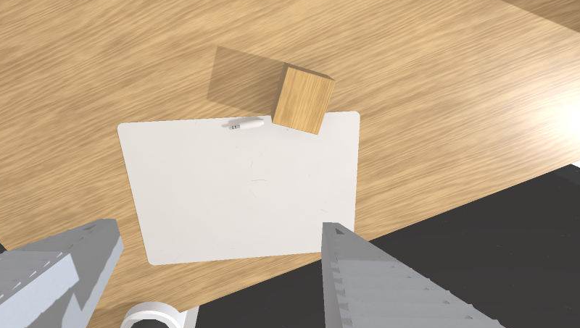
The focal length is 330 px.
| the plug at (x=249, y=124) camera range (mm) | 401 |
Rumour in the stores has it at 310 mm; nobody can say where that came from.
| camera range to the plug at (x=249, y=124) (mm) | 401 |
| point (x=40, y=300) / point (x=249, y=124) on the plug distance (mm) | 337 |
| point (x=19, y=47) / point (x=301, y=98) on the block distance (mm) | 310 |
